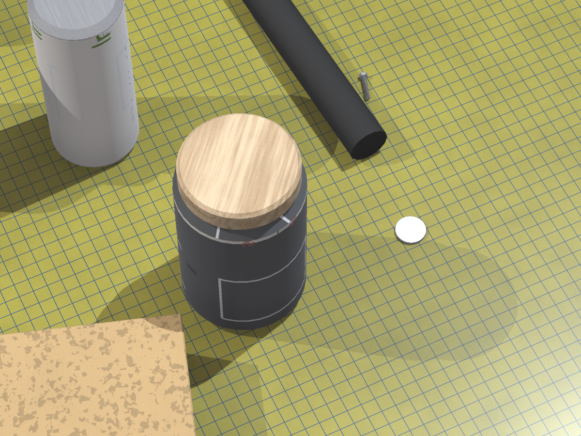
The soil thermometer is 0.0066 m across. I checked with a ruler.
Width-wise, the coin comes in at 0.018 m.
